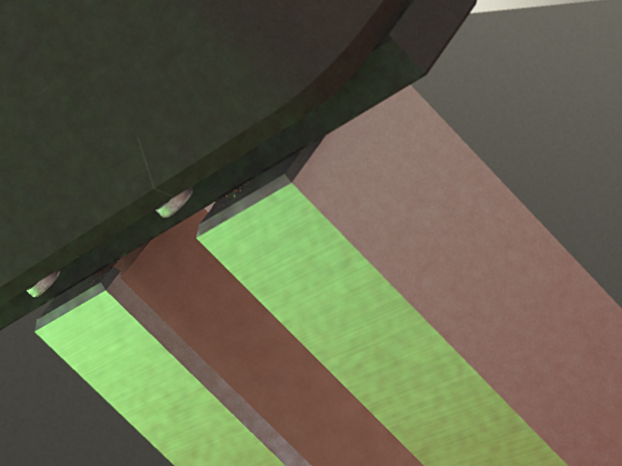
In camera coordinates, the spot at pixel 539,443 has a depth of 22.1 centimetres.
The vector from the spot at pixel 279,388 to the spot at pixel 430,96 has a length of 463.5 centimetres.
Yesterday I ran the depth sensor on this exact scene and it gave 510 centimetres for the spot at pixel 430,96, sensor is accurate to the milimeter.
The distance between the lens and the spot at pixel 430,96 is 510 centimetres.
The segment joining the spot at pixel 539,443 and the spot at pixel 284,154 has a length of 4.8 centimetres.
